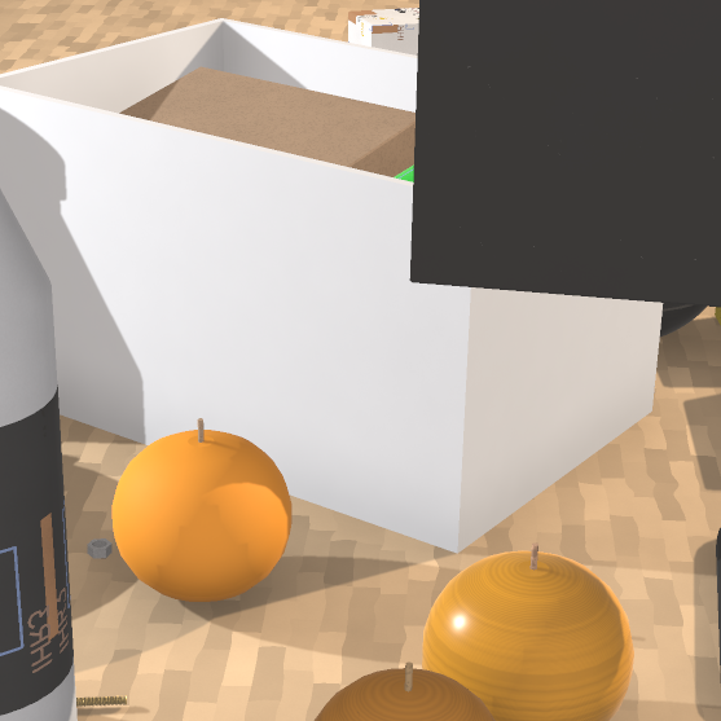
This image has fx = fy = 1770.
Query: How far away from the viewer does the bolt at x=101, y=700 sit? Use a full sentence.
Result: The camera is separated from the bolt at x=101, y=700 by 27.4 inches.
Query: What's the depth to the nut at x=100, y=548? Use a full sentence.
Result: The distance from the camera to the nut at x=100, y=548 is 31.7 inches.
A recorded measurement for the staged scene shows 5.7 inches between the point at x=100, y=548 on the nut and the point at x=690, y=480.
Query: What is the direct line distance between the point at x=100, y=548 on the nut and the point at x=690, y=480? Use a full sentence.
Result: The distance from the point at x=100, y=548 on the nut to the point at x=690, y=480 is 5.7 inches.
